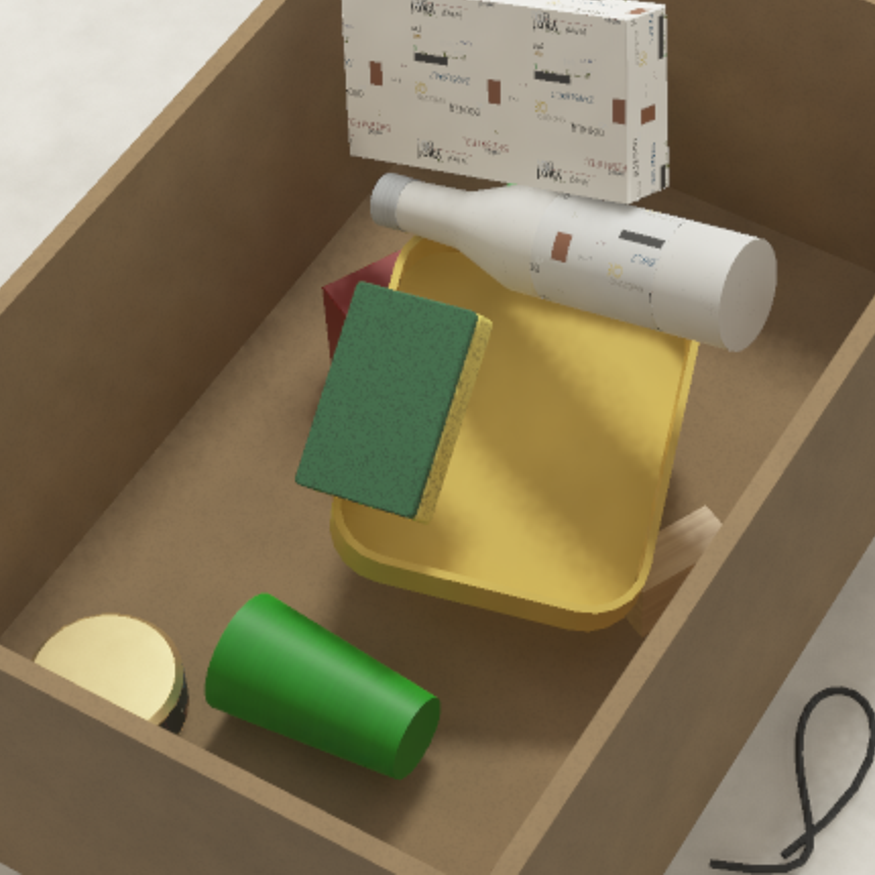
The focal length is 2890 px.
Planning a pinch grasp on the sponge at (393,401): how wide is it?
Around 0.08 meters, I'd say.

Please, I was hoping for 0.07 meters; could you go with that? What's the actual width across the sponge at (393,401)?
The sponge at (393,401): about 0.08 meters.

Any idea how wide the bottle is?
0.06 meters wide.

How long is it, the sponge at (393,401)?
0.11 meters end to end.

